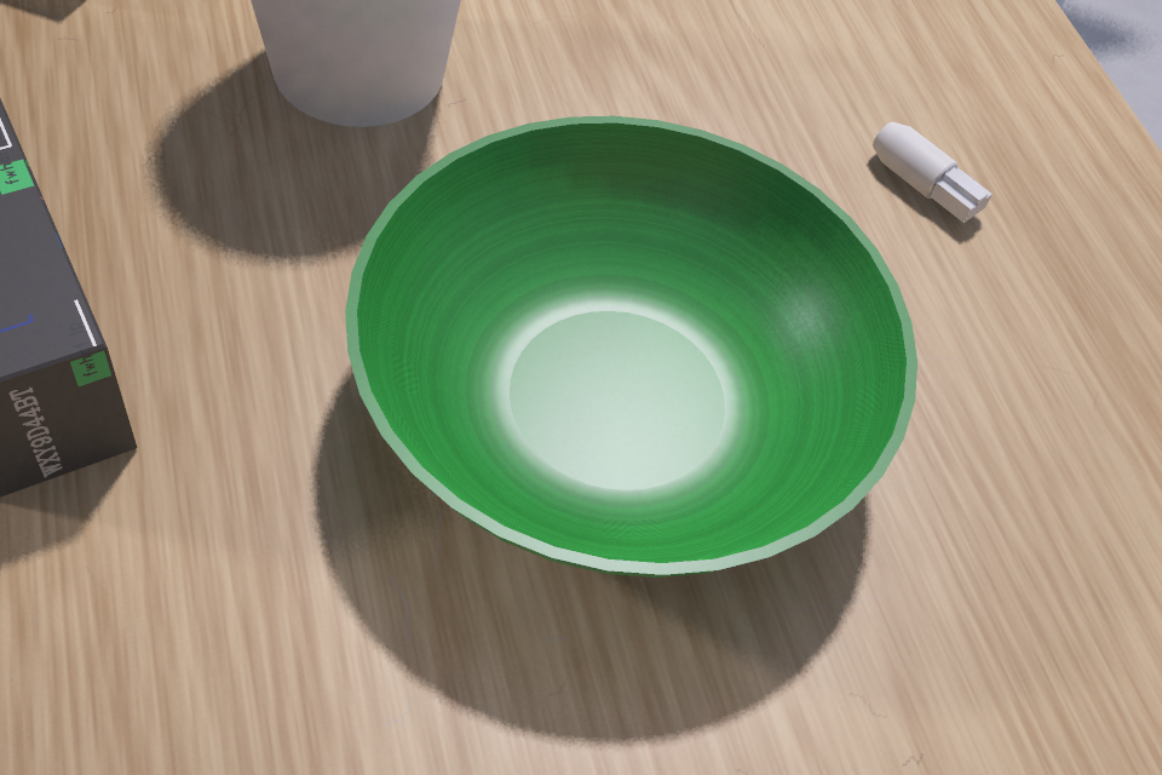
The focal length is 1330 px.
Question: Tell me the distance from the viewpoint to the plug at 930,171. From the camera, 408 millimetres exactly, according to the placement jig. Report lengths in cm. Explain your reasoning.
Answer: Depth ≈ 40.8 cm (as stated)
There's nothing to calculate: the depth is 40.8 cm.
